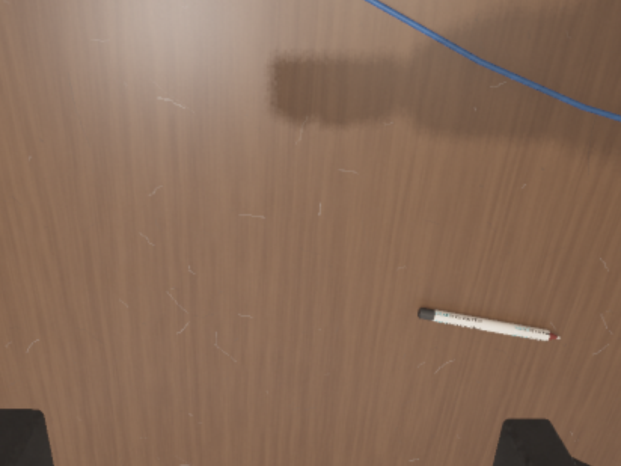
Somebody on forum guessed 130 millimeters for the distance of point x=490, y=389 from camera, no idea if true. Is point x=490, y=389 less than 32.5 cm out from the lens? No
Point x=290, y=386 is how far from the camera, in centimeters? Around 42.3 cm.
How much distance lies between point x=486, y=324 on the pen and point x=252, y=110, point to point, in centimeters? It's about 20.4 cm.
